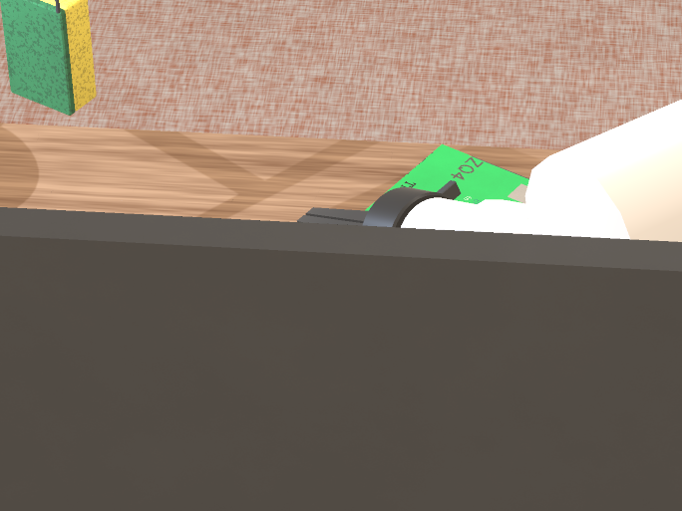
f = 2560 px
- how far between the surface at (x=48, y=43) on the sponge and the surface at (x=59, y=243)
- It's about 68.4 cm.
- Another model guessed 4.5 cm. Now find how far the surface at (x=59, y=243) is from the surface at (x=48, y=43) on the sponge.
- Close to 68.4 cm.
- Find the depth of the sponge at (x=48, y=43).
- Its depth is about 174.9 cm.
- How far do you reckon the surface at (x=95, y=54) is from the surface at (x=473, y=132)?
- Close to 53.5 cm.
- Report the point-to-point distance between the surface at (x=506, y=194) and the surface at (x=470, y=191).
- About 2.9 cm, straight-line.
